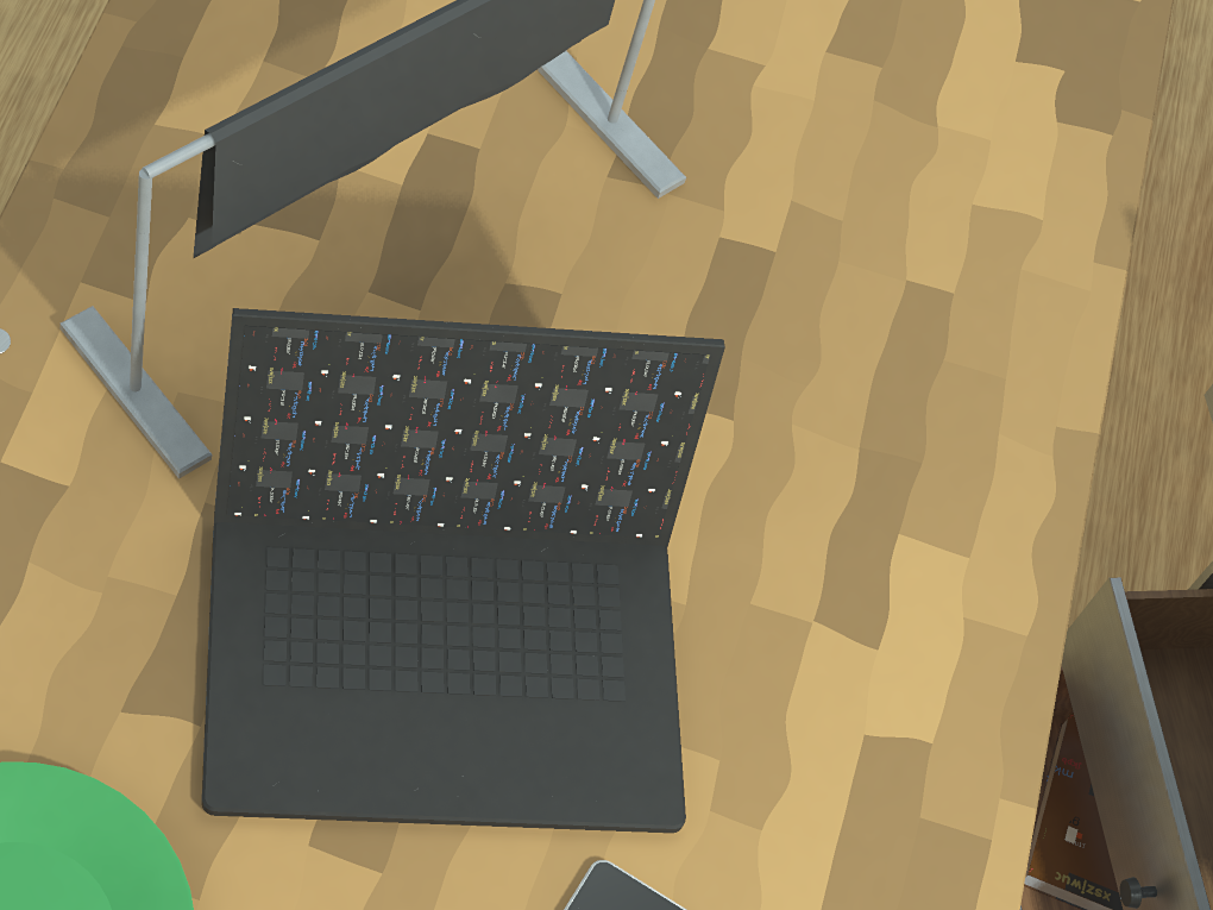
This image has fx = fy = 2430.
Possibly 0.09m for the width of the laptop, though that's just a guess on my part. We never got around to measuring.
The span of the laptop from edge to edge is 0.34m.
